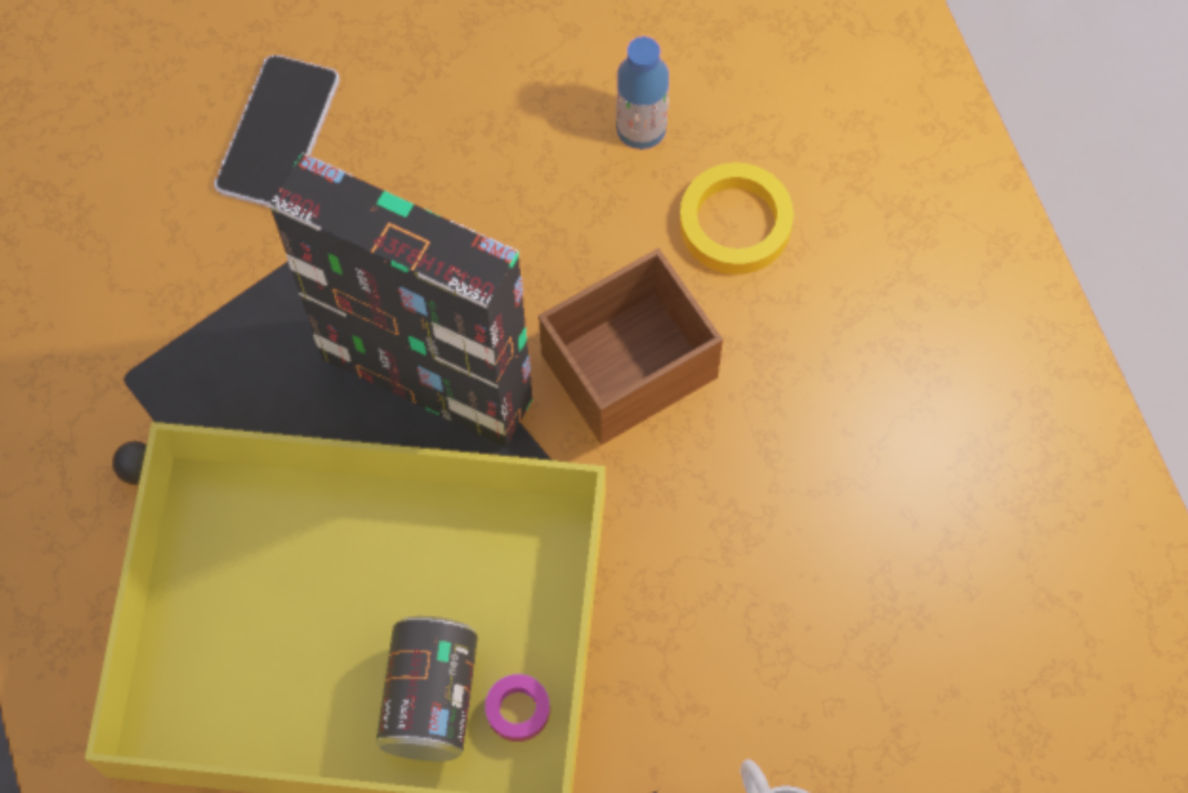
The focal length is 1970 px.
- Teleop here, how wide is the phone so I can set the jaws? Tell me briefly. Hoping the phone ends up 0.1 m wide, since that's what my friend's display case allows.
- Probably around 0.08 m.
